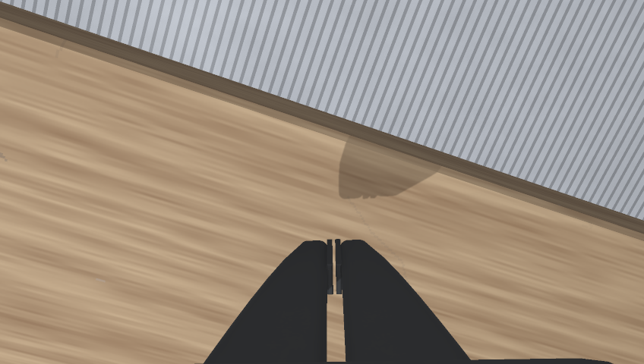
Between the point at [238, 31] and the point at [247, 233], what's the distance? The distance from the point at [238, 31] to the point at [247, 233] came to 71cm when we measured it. Using the given value, 71cm.
